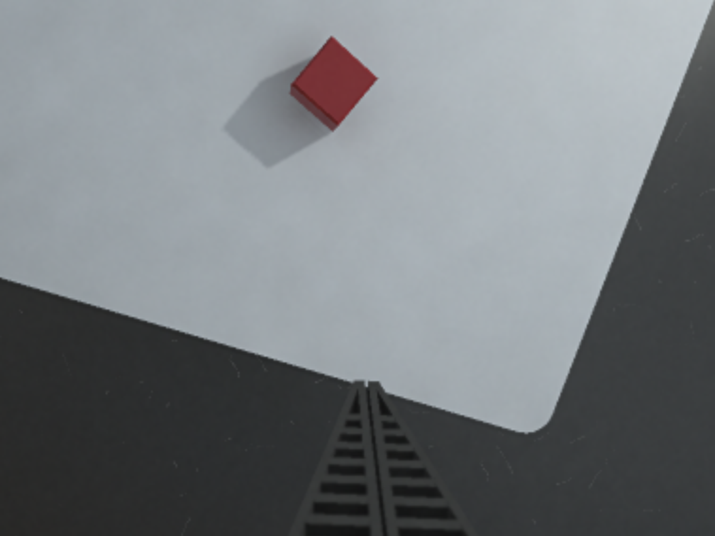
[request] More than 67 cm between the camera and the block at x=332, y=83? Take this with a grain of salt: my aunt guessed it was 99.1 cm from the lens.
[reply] No.
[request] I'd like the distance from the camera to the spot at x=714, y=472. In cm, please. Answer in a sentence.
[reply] It's roughly 35.6 cm from the lens.
